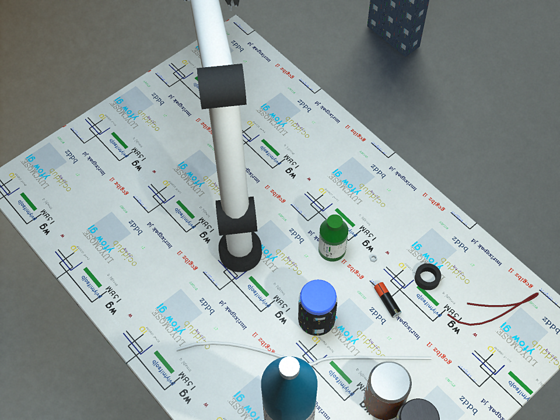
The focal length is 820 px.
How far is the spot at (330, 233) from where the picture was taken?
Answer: 1.55m
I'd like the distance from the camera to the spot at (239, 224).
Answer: 1.48m
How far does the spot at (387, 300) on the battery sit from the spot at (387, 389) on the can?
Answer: 0.22m
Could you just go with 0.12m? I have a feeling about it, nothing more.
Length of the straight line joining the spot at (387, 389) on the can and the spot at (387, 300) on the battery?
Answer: 0.22m
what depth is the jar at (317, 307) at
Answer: 1.46m
